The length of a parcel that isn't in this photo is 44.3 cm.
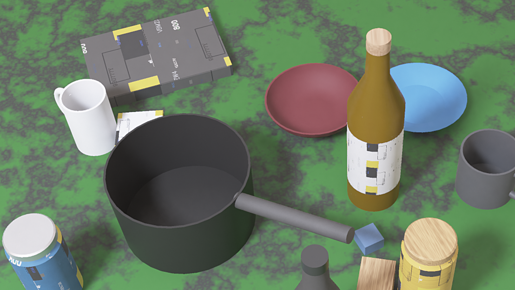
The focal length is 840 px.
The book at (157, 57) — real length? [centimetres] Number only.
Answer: 22.7
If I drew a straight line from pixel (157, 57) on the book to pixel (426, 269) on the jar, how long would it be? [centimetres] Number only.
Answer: 64.6
